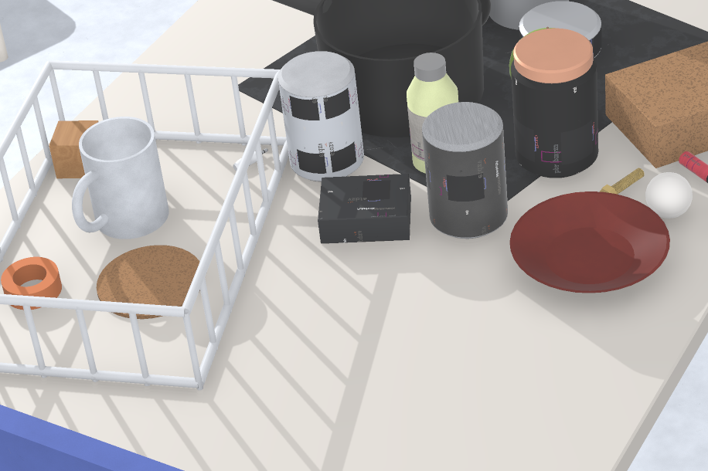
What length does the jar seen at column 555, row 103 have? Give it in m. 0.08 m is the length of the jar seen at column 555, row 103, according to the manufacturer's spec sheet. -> 0.08 m
